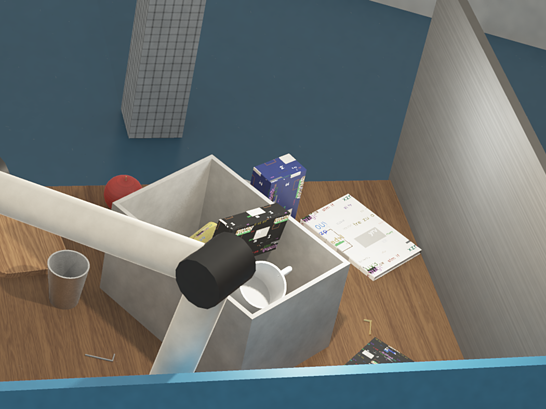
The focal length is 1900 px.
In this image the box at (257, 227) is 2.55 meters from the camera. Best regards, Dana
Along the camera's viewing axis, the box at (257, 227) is 2.55 meters out.
